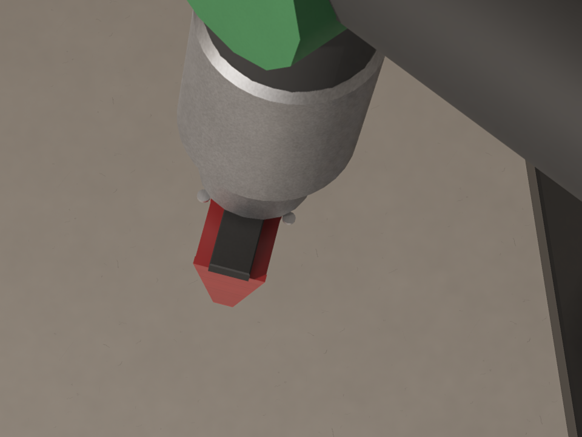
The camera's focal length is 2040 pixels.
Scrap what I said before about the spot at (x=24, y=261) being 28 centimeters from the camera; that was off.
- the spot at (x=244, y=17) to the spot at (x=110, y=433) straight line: 154 centimeters
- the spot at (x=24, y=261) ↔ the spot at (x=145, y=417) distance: 23 centimeters
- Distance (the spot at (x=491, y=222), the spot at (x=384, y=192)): 12 centimeters
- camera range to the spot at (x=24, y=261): 220 centimeters
